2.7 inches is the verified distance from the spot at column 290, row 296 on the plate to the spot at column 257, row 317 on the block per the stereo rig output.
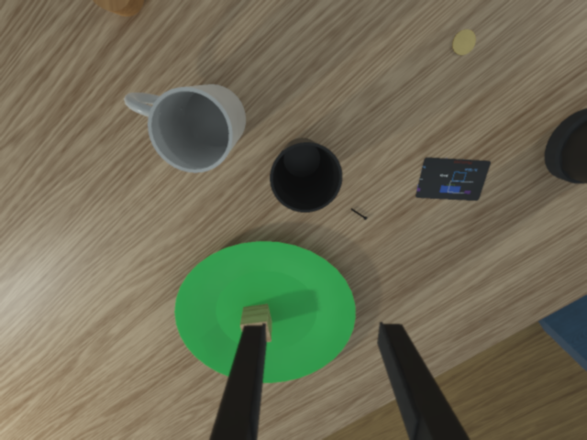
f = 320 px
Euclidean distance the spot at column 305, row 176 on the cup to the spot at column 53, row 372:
25.3 inches.
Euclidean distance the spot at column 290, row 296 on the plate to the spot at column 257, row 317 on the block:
2.7 inches.
